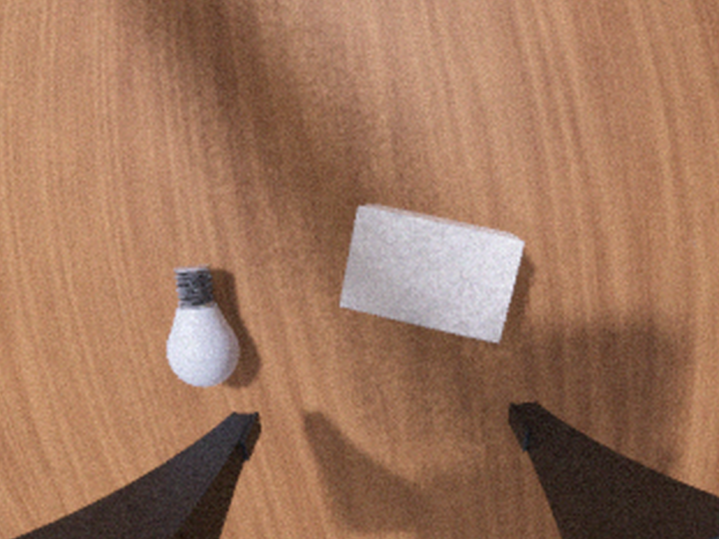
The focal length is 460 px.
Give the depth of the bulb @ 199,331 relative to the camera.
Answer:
14.7 cm
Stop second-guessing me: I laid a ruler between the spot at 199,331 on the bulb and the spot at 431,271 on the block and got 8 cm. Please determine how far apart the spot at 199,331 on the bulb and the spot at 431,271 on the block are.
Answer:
8 cm
